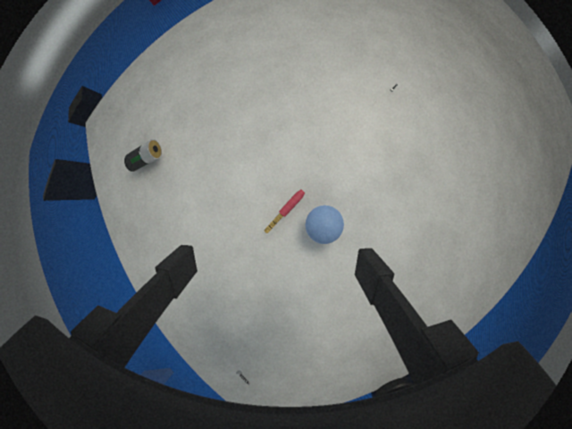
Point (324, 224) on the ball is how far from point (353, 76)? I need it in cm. 21
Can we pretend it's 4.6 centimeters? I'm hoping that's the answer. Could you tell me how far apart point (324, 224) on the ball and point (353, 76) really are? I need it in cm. 21
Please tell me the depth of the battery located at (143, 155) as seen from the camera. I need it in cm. 23.3
